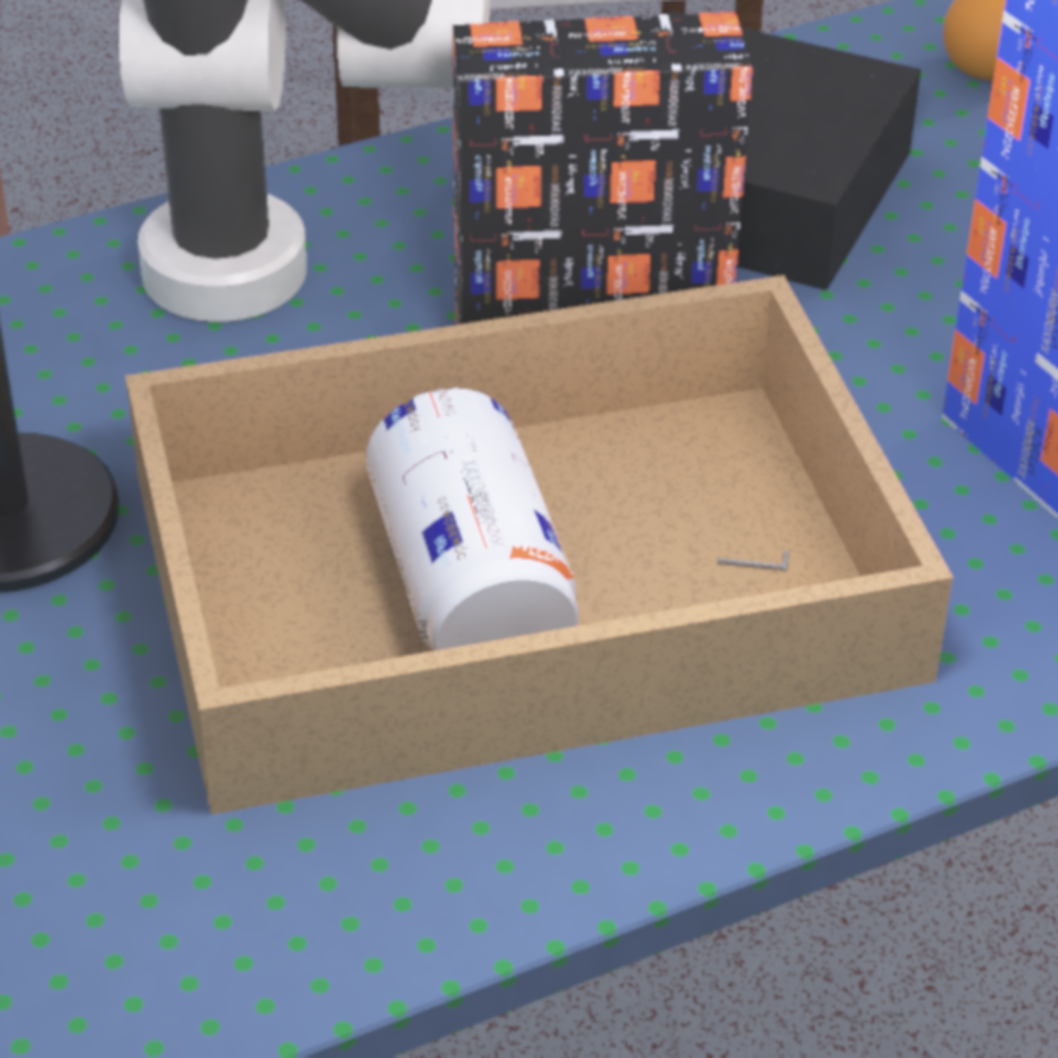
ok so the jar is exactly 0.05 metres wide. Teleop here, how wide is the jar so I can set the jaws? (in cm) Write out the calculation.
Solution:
Physical size ≈ 5.0 cm (your figure)
There's nothing to calculate: the width is 5.0 cm.
